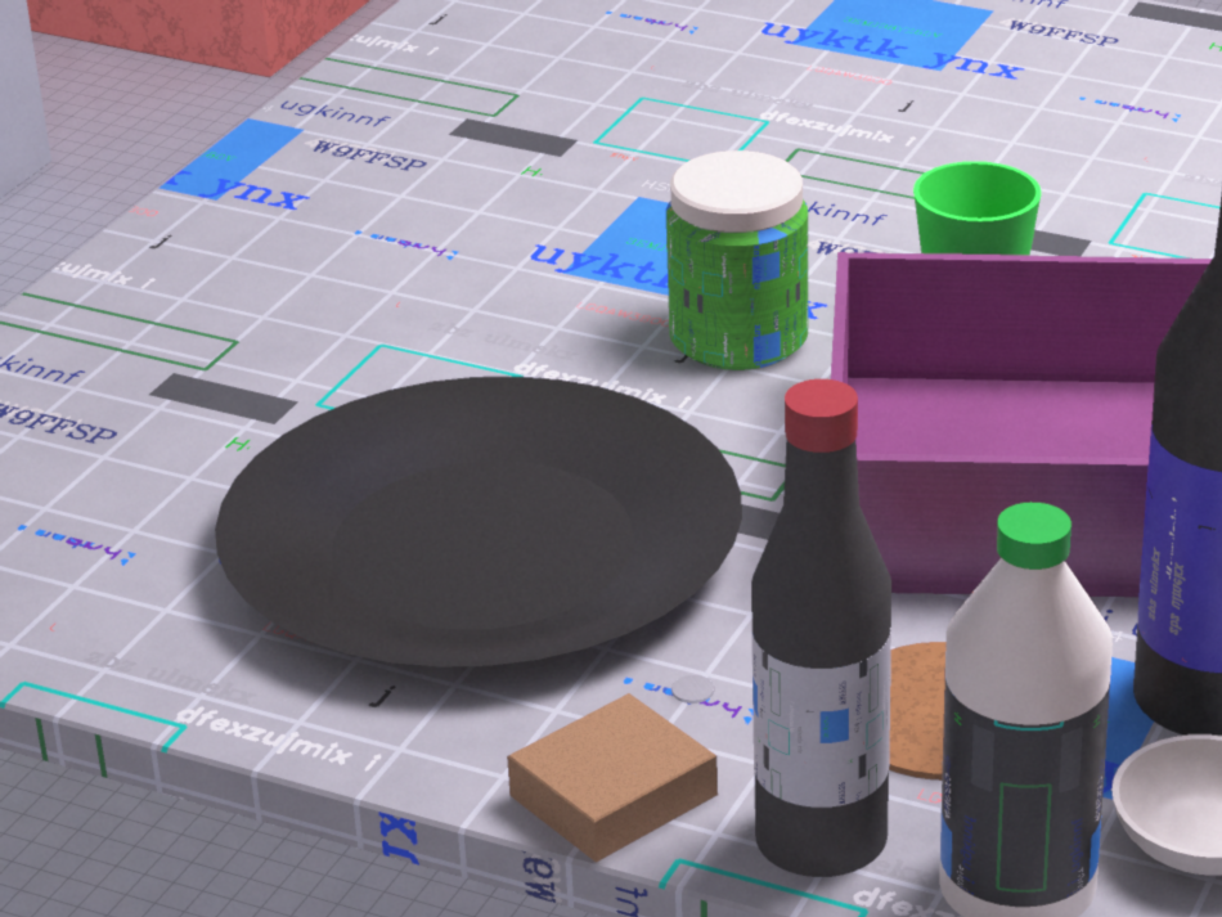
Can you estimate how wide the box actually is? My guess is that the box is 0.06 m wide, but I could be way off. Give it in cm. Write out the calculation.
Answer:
Depth ≈ 138.2 cm
Edge pixels: (538, 817), (686, 734)
Apparent size = sqrt((686 - 538)^2 + (817 - 734)^2) = 170 px
Focal length ≈ 3050 px
True size = depth * apparent size / focal length = 138.2 * 170 / 3050 = 7.7 cm
